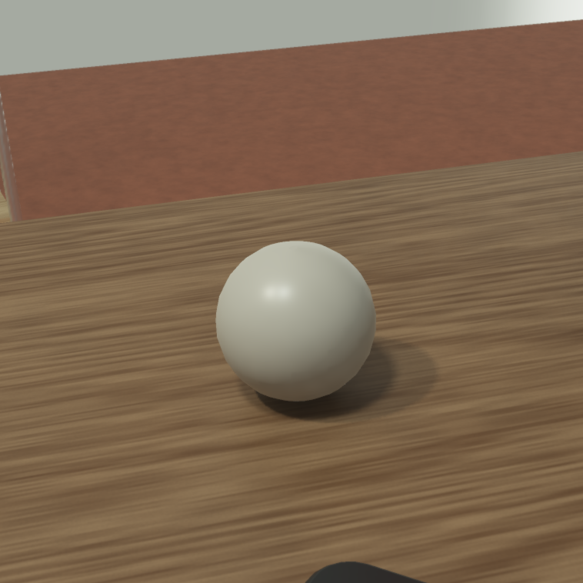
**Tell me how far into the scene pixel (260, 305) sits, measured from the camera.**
Approx. 0.262 metres.

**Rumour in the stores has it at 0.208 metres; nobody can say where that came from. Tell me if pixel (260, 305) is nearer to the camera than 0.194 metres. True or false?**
False.

